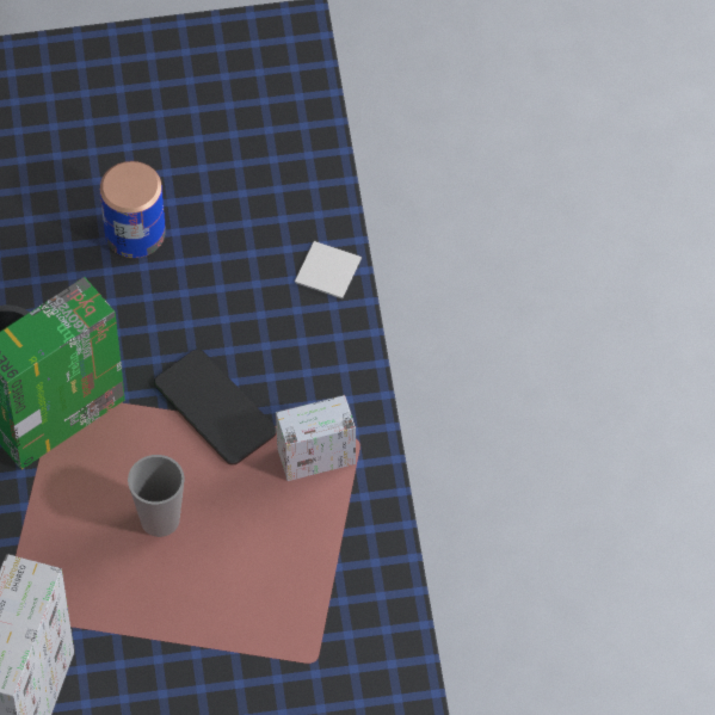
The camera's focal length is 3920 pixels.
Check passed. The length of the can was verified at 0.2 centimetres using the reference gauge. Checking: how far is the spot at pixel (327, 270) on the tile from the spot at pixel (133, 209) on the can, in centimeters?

approximately 26 centimetres

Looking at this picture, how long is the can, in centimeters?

That 0.2 centimetres doesn't fit this picture. I'd estimate 12 centimetres.

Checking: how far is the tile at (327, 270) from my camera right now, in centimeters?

approximately 477 centimetres

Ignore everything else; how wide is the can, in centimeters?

approximately 7 centimetres

